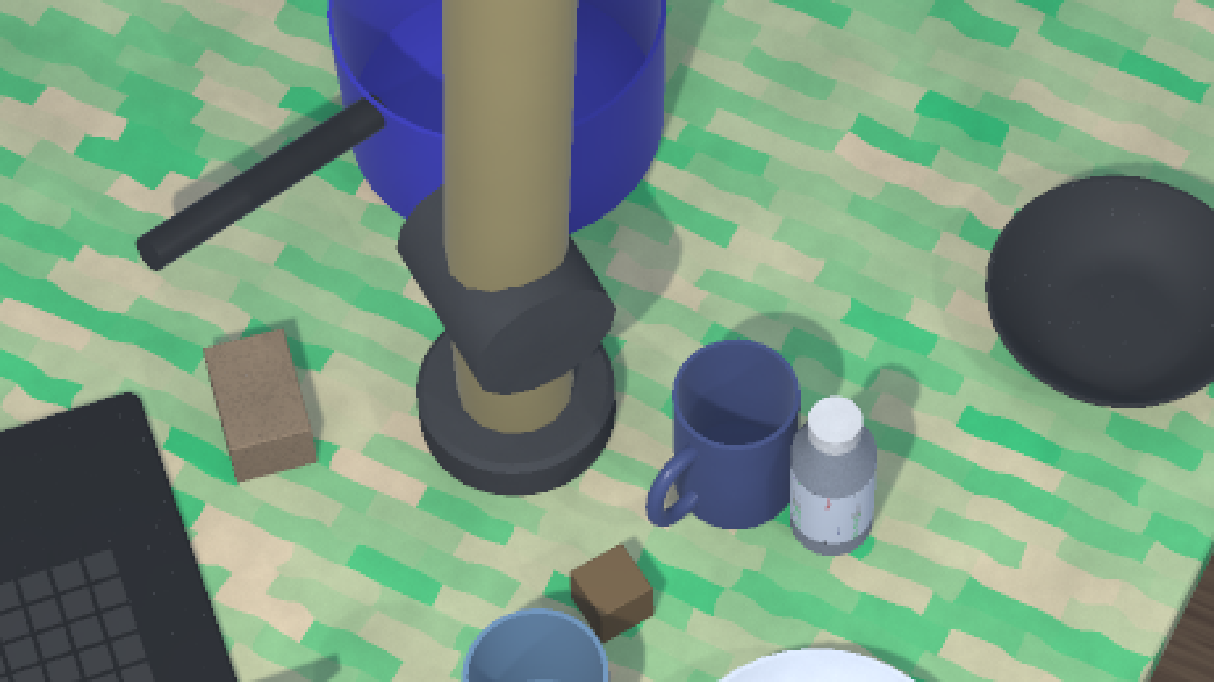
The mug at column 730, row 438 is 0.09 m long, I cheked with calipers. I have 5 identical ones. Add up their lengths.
0.45 m
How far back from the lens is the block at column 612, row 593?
1.86 m
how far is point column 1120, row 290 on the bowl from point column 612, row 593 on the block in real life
0.31 m
